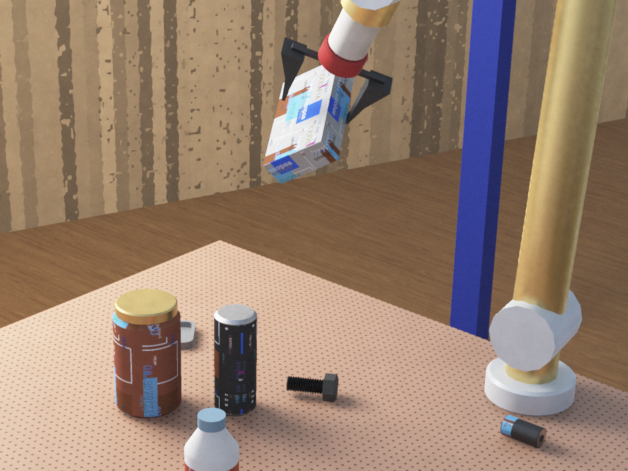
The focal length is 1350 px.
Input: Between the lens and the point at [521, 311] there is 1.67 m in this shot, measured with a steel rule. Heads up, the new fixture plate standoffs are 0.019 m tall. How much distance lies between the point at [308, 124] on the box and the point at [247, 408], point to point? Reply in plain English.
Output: 0.37 m
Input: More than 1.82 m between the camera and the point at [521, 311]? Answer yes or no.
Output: No
